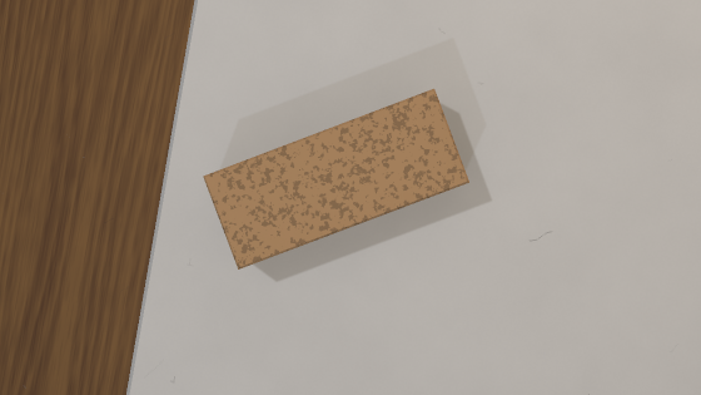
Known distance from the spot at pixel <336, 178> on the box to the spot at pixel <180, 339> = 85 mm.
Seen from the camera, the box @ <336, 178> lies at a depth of 204 mm.
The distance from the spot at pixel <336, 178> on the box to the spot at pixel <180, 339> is 85 mm.
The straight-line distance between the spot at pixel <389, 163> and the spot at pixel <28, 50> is 811 mm.
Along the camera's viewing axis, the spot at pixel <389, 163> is 204 mm out.
